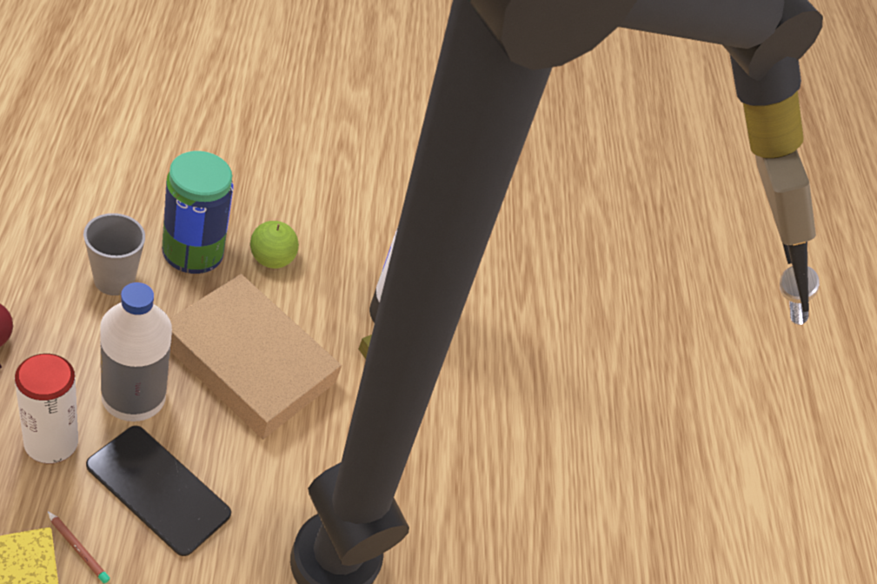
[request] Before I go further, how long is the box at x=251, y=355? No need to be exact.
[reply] ~18 centimetres
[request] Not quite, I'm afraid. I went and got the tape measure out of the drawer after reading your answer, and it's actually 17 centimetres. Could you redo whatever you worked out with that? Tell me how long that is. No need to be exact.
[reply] 17 centimetres
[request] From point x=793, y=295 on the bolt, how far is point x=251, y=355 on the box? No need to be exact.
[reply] ~57 centimetres
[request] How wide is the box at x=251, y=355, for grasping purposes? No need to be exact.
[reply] ~12 centimetres
